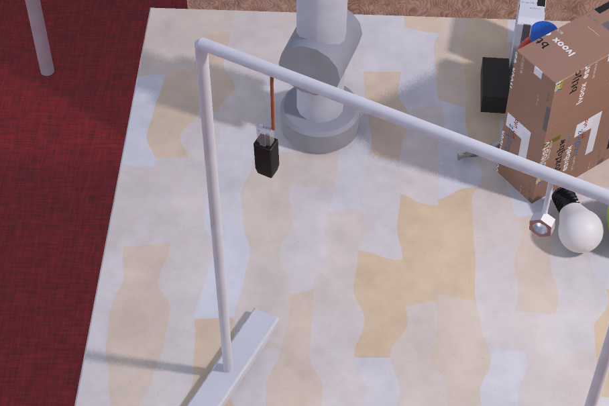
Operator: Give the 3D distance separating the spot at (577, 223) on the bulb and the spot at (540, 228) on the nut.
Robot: 483 mm
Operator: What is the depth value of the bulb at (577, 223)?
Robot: 1399 mm
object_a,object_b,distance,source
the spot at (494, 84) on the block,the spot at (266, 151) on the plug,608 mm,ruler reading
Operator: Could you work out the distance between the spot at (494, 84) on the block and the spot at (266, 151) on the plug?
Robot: 608 mm
